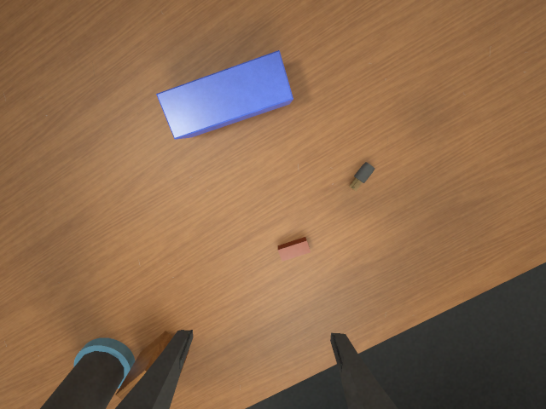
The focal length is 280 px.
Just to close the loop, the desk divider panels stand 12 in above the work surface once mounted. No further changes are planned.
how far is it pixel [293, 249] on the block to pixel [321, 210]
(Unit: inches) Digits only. 2.7
